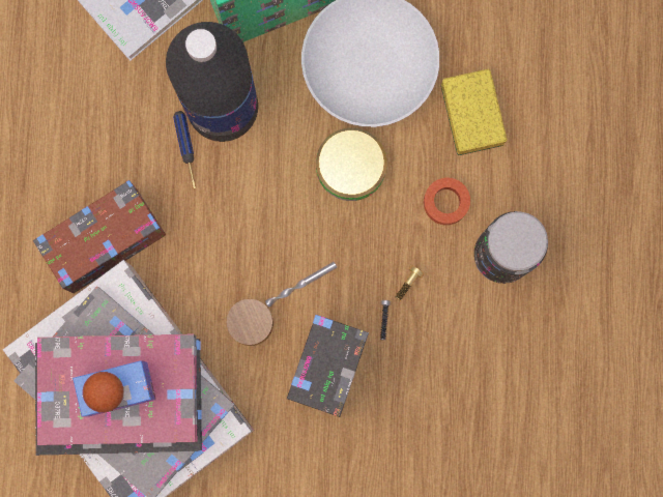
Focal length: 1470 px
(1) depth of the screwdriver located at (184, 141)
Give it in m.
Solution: 1.78 metres
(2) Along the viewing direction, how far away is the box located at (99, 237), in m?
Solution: 1.7 metres
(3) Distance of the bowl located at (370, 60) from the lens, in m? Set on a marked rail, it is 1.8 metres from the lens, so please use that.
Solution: 1.8 metres
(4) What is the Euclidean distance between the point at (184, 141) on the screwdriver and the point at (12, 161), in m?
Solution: 0.21 metres
